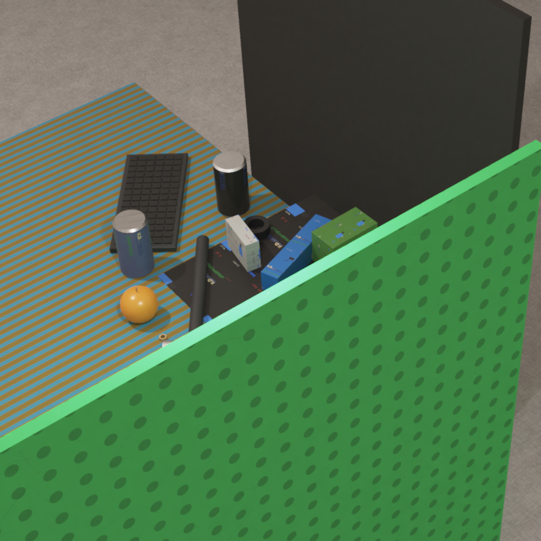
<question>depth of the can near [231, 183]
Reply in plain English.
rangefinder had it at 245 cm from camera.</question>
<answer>No need to estimate: it's 245 cm.</answer>
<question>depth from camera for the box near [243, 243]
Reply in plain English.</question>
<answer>The depth is 235 cm.</answer>
